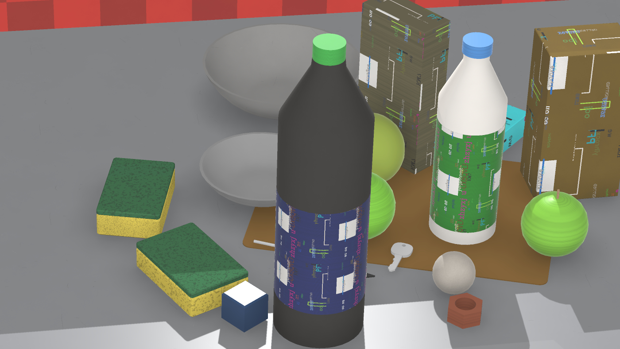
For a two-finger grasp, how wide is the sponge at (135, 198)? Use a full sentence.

Measured across, the sponge at (135, 198) comes to 0.07 meters.

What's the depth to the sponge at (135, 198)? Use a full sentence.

The sponge at (135, 198) is at a depth of 2.15 meters.

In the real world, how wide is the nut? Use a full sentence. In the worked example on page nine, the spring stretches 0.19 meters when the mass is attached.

The width of the nut is 0.03 meters.

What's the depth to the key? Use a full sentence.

The z-distance from the camera to the key is 2.13 meters.

